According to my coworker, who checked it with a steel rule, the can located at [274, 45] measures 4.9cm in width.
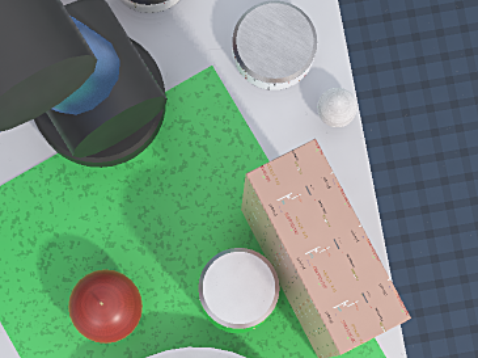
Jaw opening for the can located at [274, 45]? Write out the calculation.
Actual span ≈ 4.9 cm (given)
There's nothing to calculate: the width is 4.9 cm.
